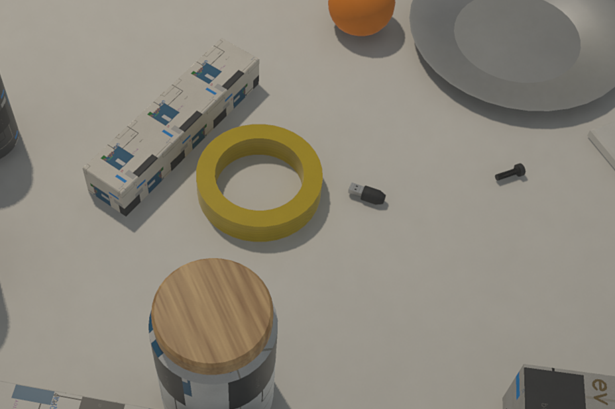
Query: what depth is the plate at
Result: 34.8 in
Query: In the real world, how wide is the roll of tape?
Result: 4.2 in
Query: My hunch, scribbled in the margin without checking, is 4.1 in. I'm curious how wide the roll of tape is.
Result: 4.2 in
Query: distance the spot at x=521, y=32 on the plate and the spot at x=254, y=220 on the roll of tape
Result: 13.9 in
